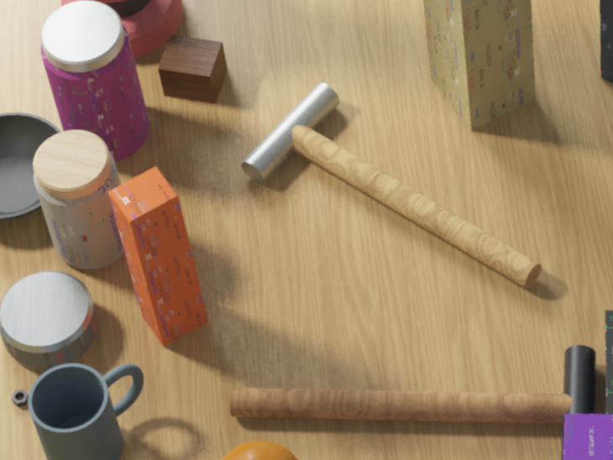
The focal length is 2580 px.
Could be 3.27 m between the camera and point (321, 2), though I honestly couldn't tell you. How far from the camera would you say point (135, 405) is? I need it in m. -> About 2.21 m
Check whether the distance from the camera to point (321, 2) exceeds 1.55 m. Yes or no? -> Yes
